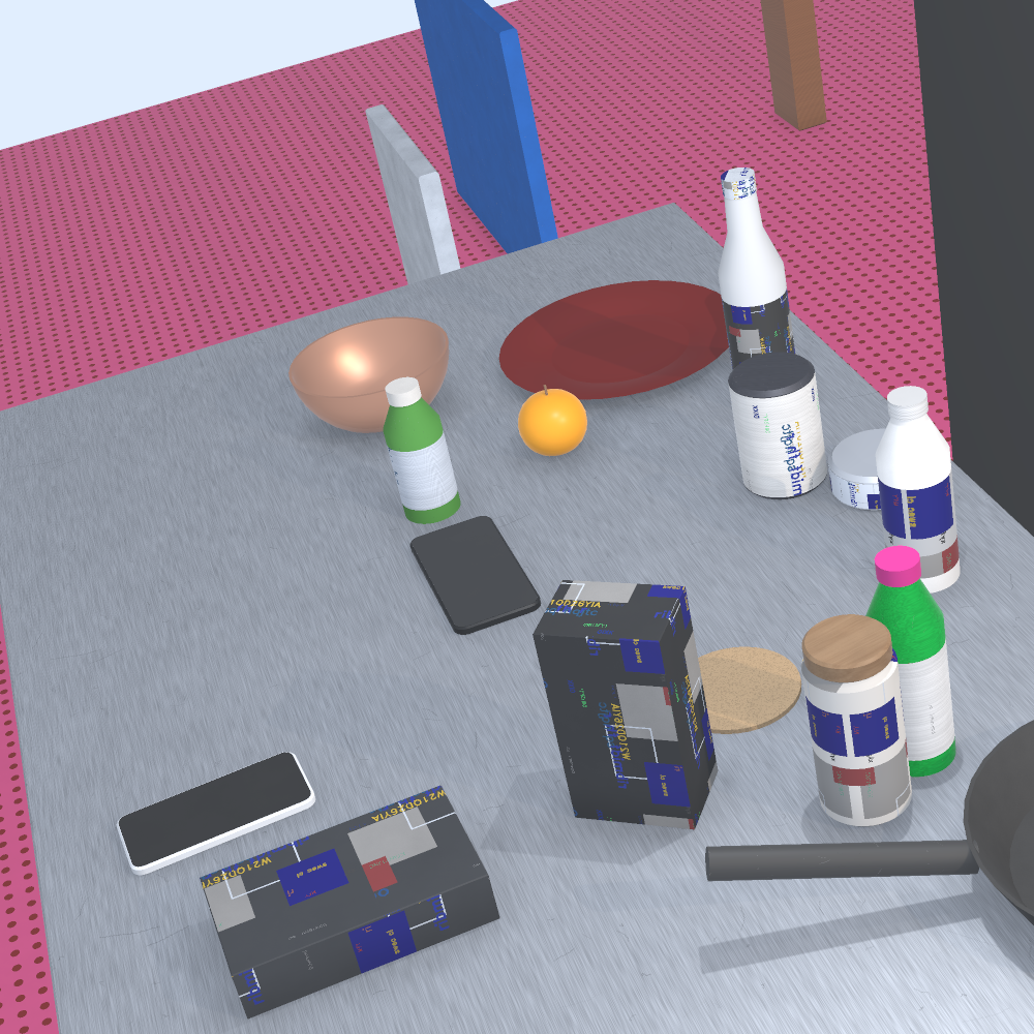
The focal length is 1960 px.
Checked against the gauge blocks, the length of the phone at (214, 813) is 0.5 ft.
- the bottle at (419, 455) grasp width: 0.2 ft.
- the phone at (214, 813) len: 0.5 ft.
